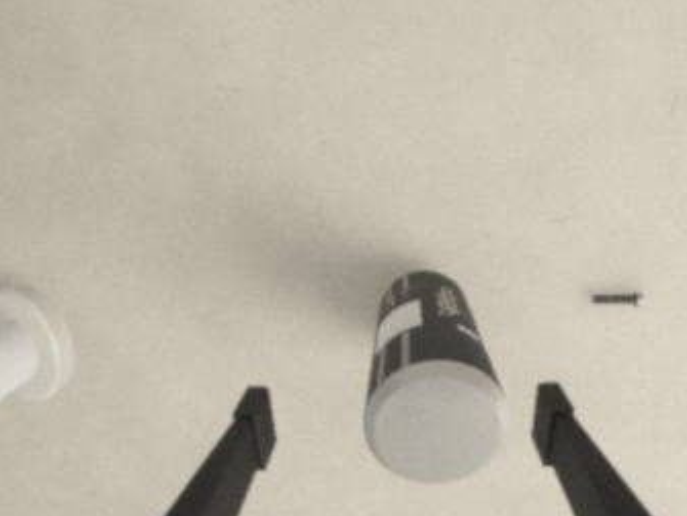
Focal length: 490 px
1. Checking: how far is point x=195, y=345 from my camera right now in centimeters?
31.6 centimeters
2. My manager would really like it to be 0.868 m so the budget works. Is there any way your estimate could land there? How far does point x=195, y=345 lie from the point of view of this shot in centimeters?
31.6 centimeters
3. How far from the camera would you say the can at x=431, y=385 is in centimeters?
15.9 centimeters
